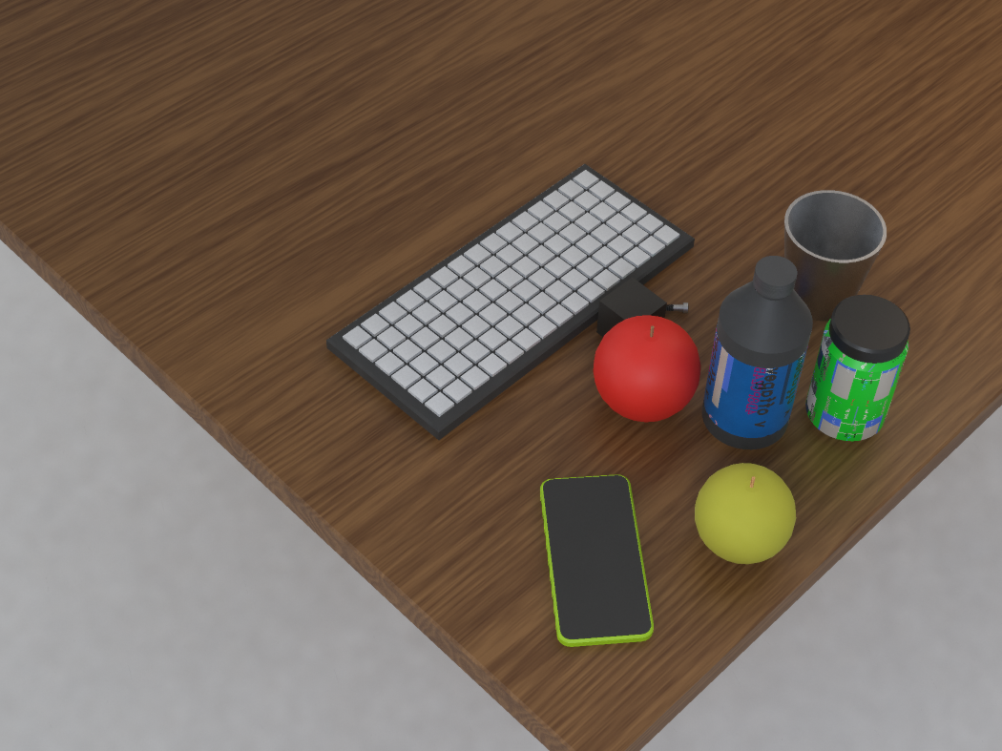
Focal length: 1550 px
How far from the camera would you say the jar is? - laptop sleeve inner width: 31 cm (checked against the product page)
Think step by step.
Physical size ≈ 11.7 cm
Opposite edges: (835, 437), (879, 297)
Apparent size = √((879 − 835)² + (437 − 297)²) = 147 px
Depth = focal length × physical size / apparent size = 1550 × 11.7 / 147 = 123.4 cm
